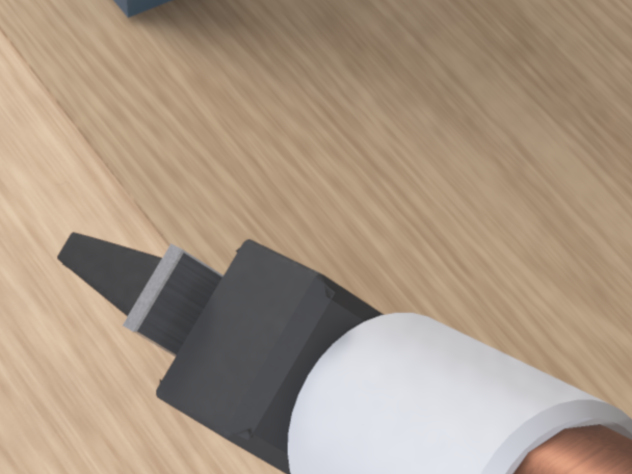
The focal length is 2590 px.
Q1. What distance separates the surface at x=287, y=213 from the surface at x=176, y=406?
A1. A string stretched from the surface at x=287, y=213 to the surface at x=176, y=406 would measure 145 cm.

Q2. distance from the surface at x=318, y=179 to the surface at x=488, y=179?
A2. Taking depth into account, the surface at x=318, y=179 and the surface at x=488, y=179 are 13.5 cm apart.

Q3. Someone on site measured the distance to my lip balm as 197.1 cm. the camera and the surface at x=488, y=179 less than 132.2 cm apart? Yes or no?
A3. No.

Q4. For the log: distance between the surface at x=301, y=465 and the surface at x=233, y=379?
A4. As the crow flies, the surface at x=301, y=465 to the surface at x=233, y=379 is 2.5 cm.

